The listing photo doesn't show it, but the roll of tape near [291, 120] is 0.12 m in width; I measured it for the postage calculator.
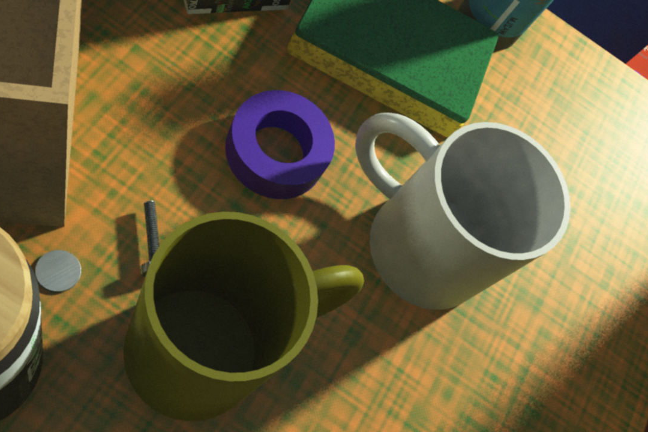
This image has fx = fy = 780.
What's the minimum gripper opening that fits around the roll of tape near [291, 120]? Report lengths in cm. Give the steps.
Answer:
Physical size = 12.0 cm, as given
There's nothing to calculate: the width is 12.0 cm.
